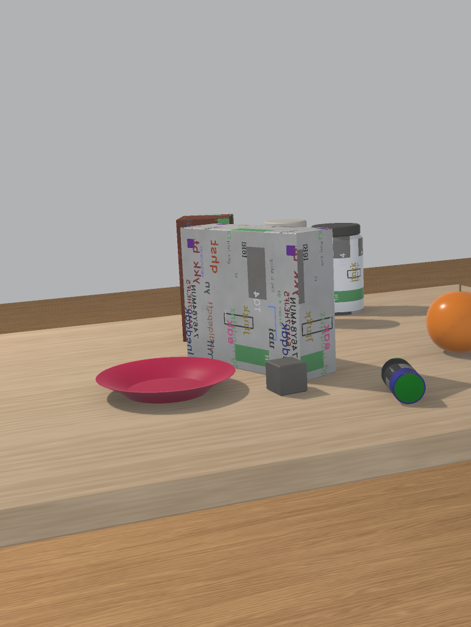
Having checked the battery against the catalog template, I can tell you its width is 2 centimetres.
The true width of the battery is 2 centimetres.
